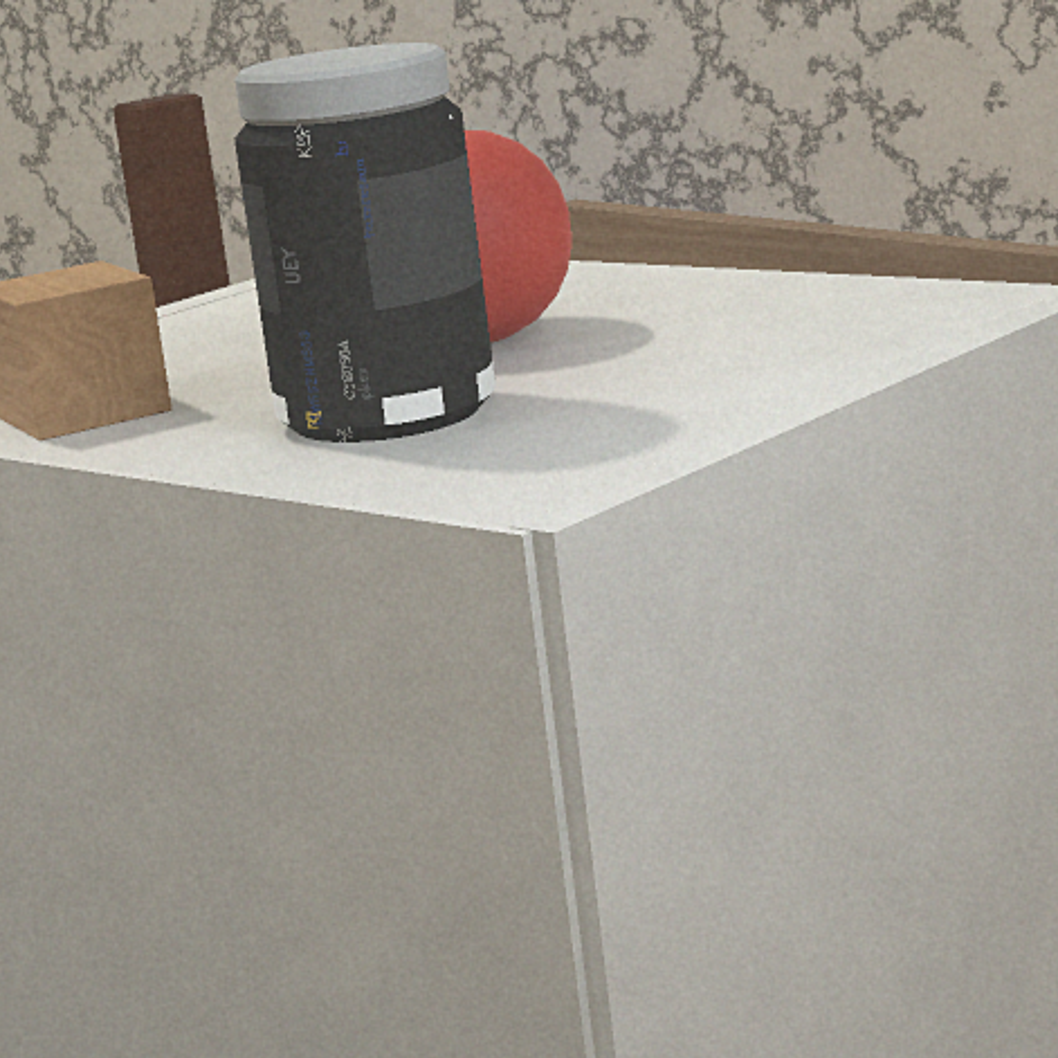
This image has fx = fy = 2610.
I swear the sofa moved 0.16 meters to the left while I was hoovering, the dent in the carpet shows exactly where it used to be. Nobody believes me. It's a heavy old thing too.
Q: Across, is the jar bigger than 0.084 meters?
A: No.
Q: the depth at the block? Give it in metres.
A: 0.85 meters.
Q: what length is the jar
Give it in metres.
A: 0.118 meters.
